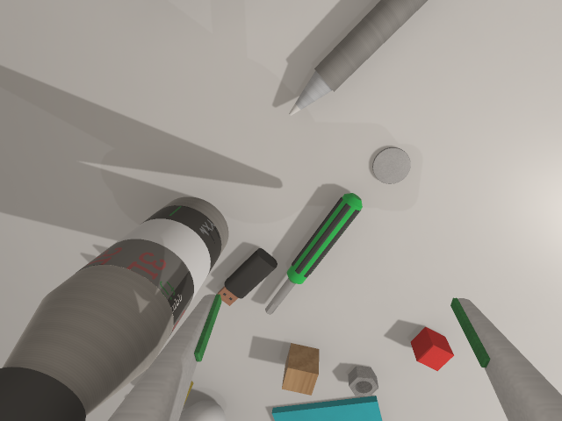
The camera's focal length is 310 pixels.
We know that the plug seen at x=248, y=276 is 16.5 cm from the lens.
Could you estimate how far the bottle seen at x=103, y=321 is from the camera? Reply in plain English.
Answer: That's 8.7 cm.
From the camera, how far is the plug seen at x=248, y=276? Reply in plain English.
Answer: 16.5 cm.
